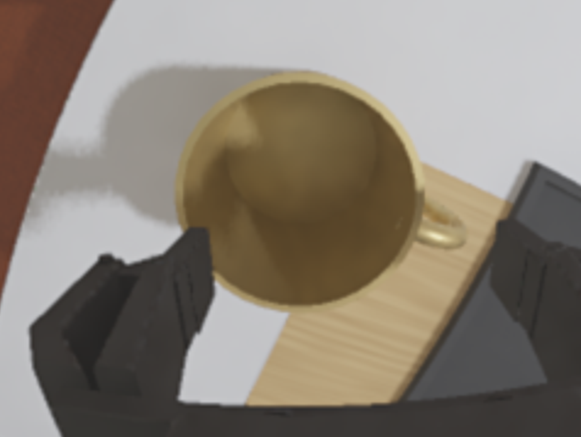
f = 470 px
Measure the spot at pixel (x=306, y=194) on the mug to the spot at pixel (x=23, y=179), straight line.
112.1cm
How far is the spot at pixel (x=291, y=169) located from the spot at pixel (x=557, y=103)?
16.4cm
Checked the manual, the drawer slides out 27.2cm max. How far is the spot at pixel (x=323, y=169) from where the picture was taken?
25.1cm
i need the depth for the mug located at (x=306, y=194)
25.6cm
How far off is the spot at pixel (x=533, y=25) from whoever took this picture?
22.5cm
